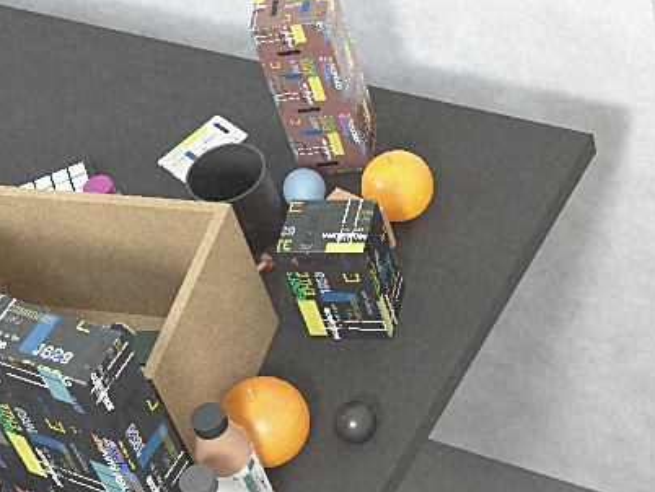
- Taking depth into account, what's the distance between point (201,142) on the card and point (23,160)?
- 0.2m
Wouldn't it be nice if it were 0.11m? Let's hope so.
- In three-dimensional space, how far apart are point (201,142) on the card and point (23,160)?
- 0.2m
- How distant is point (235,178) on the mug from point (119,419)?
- 0.49m
